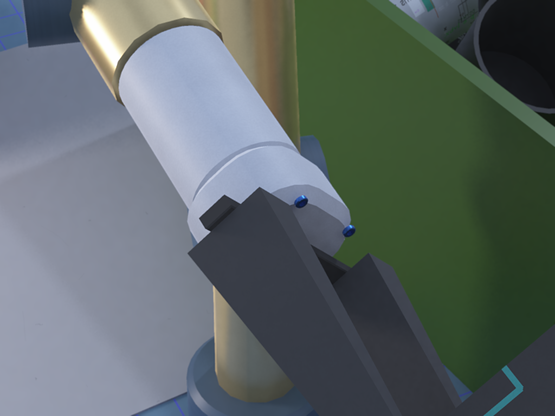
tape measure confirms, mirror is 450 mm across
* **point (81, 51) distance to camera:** 1222 mm
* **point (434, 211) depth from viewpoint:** 916 mm
